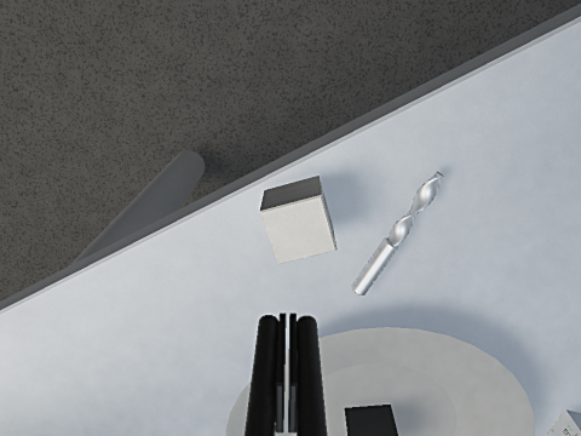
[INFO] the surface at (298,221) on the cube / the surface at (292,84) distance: 959 mm
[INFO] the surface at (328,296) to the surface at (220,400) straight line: 126 mm
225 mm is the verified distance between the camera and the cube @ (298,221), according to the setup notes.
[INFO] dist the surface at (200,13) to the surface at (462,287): 1008 mm
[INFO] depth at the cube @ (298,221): 225 mm
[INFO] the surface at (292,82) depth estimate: 1113 mm
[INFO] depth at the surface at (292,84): 1115 mm
